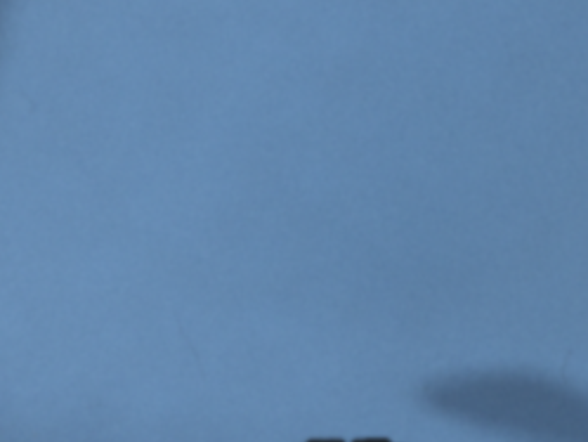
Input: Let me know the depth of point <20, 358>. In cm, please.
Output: Around 16.2 cm.
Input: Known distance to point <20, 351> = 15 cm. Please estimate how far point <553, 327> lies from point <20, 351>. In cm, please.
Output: 8.6 cm
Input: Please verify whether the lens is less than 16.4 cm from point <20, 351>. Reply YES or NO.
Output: YES
